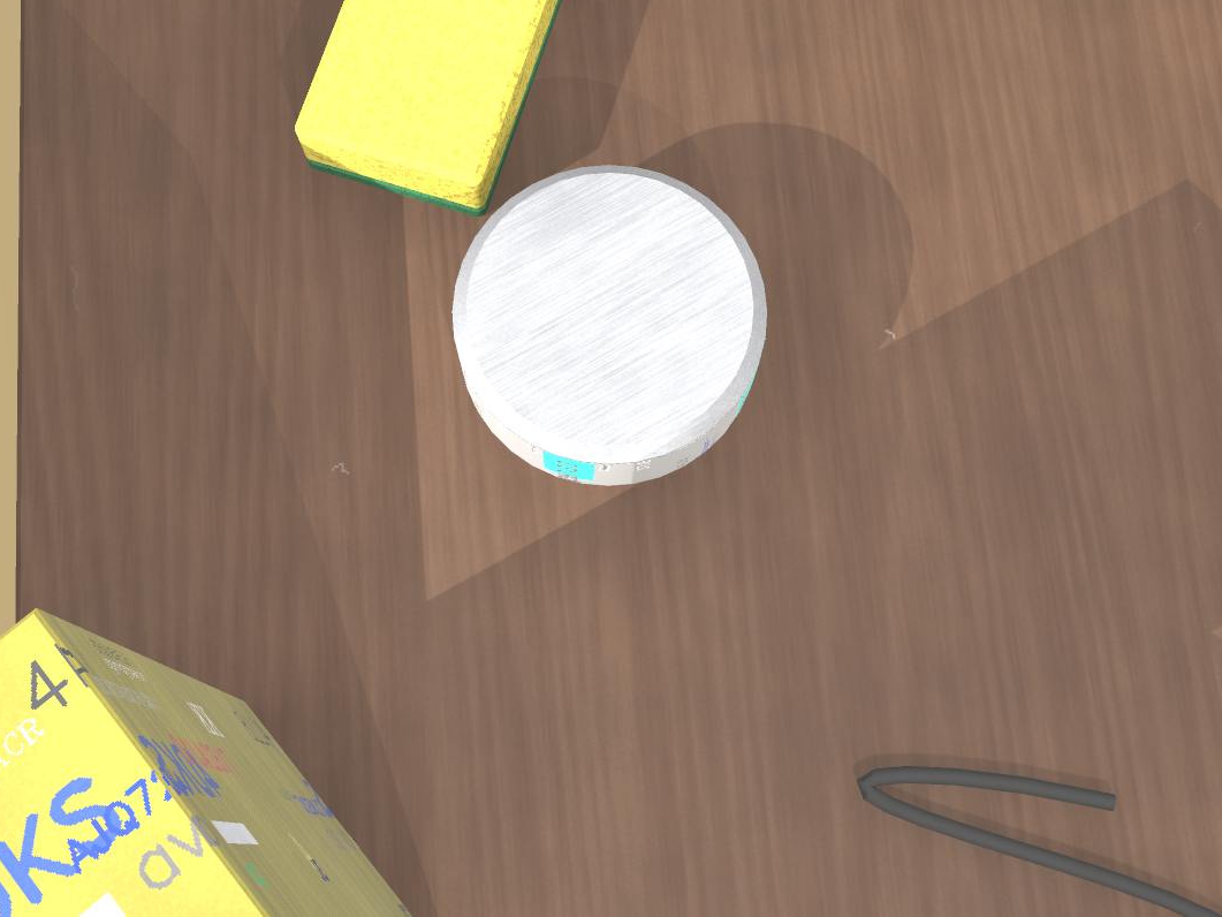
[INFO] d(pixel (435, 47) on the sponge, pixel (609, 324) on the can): 10 cm
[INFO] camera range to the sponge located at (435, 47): 47.6 cm
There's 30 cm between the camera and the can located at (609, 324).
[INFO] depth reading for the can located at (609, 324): 30 cm
